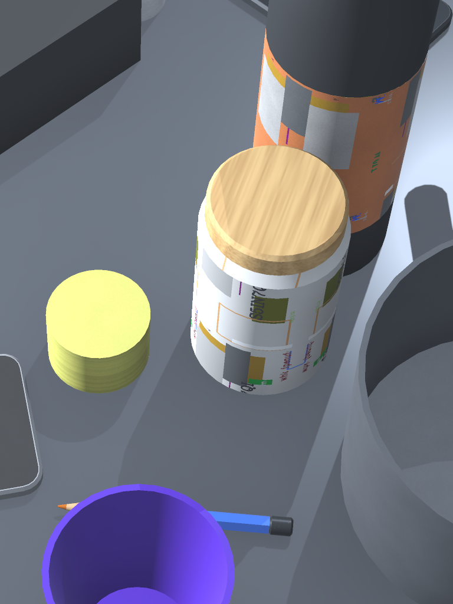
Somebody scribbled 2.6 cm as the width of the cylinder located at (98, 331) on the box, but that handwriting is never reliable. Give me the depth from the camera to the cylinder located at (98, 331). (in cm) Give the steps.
Actual size ≈ 5.0 cm
Edges: (47, 331), (149, 331)
Apparent size = 149 − 47 = 102 px
Focal length ≈ 1720 px
Depth = focal length × actual size / apparent size = 1720 × 5.0 / 102 = 84.3 cm
